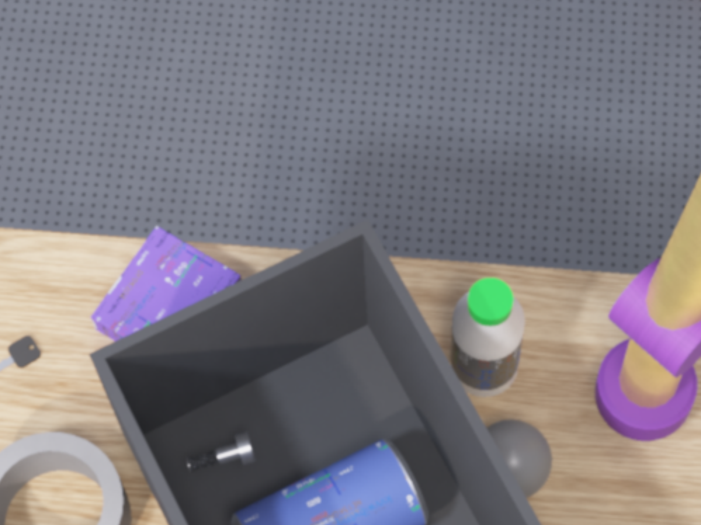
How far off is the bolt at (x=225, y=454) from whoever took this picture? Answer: 1.41 m.
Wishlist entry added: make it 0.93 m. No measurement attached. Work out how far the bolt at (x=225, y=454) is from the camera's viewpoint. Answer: 1.41 m.
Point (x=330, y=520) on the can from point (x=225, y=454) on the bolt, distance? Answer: 0.11 m.
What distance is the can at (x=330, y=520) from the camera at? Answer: 1.34 m.
